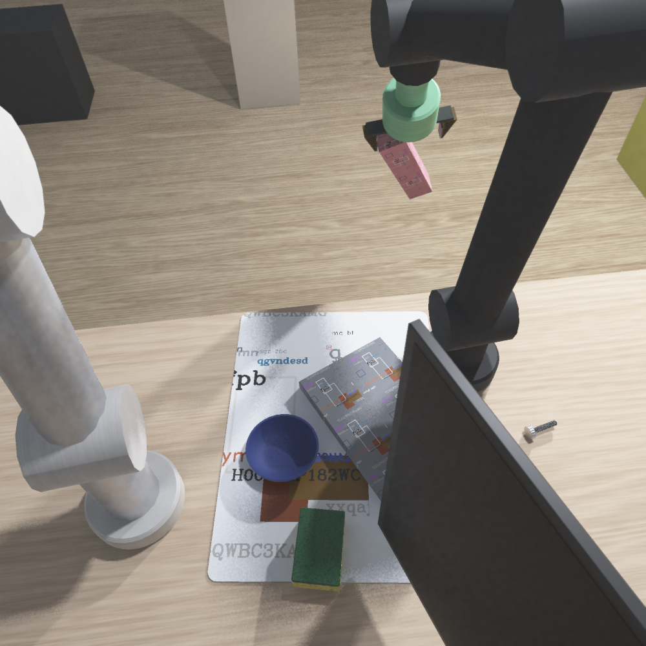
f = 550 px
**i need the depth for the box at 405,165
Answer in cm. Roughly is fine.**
94 cm

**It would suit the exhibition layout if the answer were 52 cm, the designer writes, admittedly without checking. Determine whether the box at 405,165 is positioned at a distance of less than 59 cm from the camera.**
No

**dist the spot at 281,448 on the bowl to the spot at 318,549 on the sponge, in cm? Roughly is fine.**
16 cm

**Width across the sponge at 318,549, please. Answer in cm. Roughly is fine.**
6 cm

